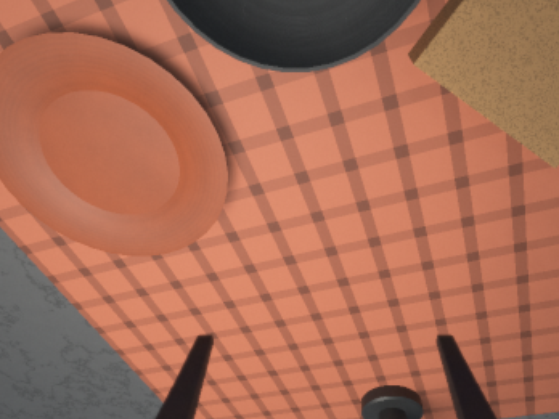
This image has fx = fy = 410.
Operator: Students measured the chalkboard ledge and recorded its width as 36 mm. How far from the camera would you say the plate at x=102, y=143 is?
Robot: 406 mm
